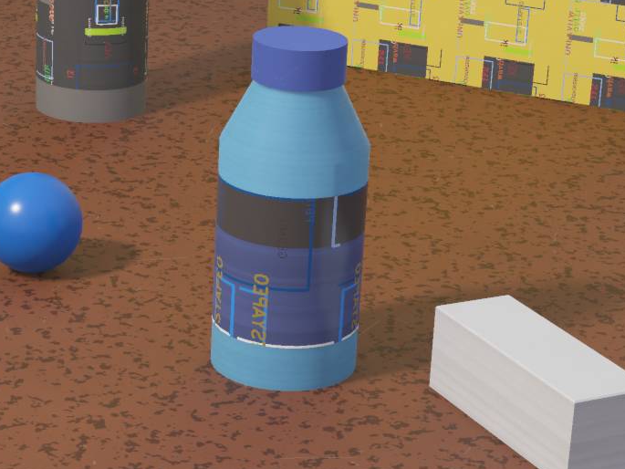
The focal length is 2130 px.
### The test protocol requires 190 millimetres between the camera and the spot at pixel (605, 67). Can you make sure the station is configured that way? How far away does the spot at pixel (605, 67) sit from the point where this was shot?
998 millimetres.

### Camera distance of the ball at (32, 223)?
749 millimetres.

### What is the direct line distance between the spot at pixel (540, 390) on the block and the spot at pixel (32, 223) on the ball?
207 millimetres.

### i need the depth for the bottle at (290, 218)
665 millimetres.

